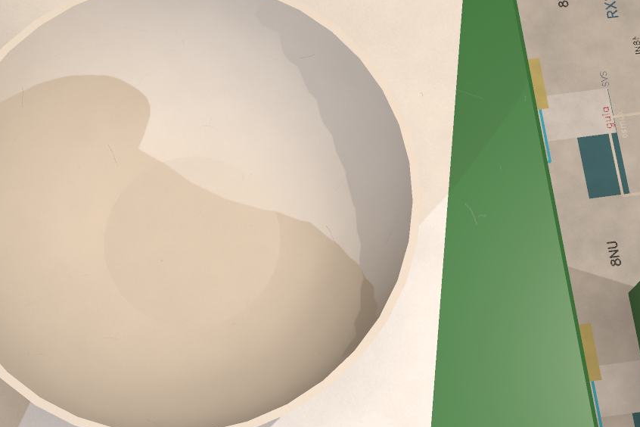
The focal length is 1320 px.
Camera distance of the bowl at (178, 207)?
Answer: 52.8 centimeters
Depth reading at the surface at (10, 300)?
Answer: 49 centimeters
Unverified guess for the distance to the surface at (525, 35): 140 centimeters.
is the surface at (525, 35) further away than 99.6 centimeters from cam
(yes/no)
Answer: yes
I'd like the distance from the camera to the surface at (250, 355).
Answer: 50.3 centimeters
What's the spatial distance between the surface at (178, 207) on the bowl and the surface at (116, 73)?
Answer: 5.8 centimeters
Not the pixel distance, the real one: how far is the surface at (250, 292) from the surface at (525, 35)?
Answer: 100.5 centimeters
